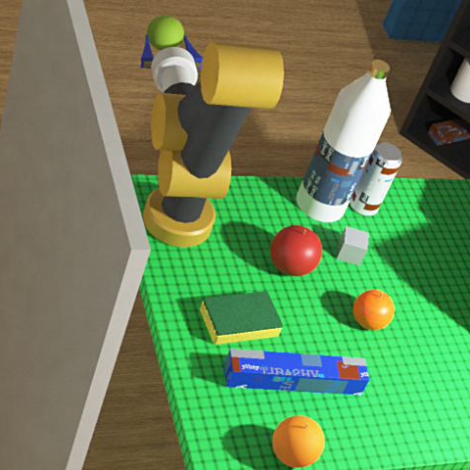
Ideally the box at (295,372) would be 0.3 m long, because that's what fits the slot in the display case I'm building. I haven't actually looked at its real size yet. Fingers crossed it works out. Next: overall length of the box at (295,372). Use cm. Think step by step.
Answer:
Depth ≈ 179.4 cm
Edge pixels: (224, 367), (369, 376)
Size in pixels = √((369 - 224)² + (376 - 367)²) = 145 px
Focal length ≈ 1220 px
Actual size = depth × size in pixels / focal length = 179.4 × 145 / 1220 = 21.3 cm
